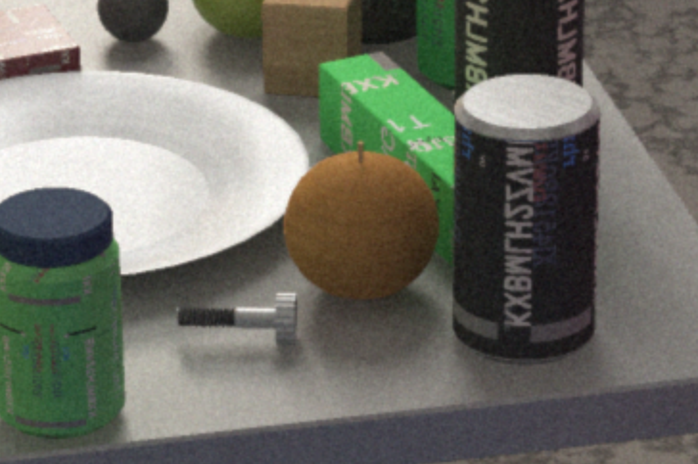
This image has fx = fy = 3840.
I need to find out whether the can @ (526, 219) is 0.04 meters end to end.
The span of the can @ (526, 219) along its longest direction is 0.13 meters.
